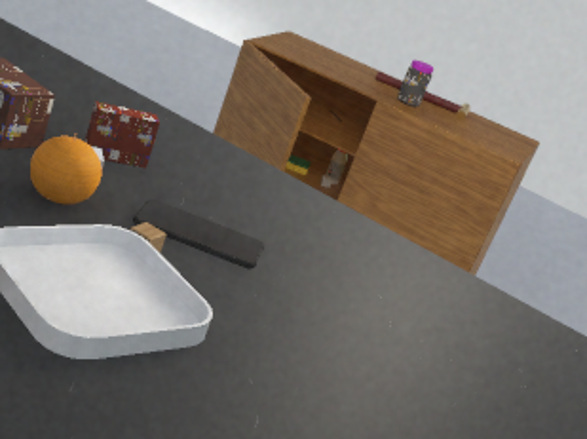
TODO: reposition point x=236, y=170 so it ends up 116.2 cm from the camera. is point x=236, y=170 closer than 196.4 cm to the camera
Yes
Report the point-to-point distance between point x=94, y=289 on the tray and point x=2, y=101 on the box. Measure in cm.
35.1 cm
